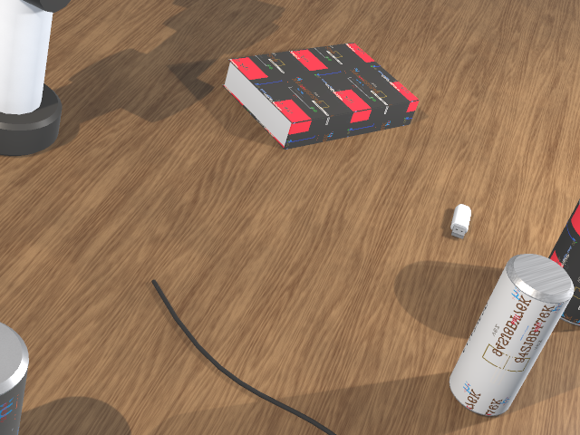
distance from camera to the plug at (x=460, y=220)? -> Along the camera's viewing axis, the plug at (x=460, y=220) is 1.031 m out.
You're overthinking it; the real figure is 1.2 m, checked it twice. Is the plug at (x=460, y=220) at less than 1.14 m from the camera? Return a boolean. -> false
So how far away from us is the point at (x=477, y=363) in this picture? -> Along the camera's viewing axis, the point at (x=477, y=363) is 0.951 m out.
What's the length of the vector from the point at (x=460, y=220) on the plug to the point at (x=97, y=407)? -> A straight line from the point at (x=460, y=220) on the plug to the point at (x=97, y=407) would be 0.506 m long.
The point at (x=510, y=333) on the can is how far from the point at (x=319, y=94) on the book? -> The Euclidean distance from the point at (x=319, y=94) on the book to the point at (x=510, y=333) on the can measures 0.475 m.
